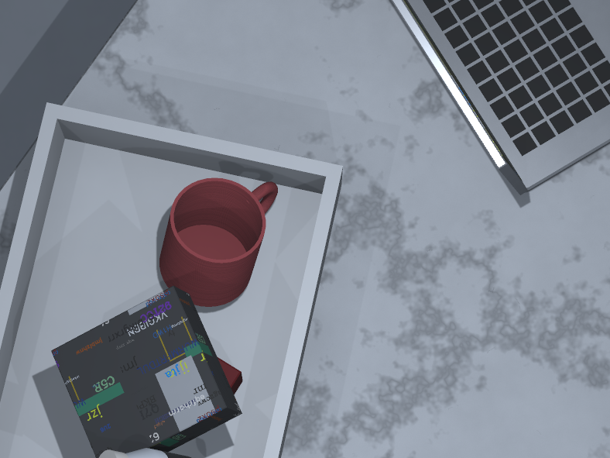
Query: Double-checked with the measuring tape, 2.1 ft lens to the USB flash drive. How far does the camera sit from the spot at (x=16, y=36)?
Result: 10 ft
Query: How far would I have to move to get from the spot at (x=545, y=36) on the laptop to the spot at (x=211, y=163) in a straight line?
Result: 1 ft
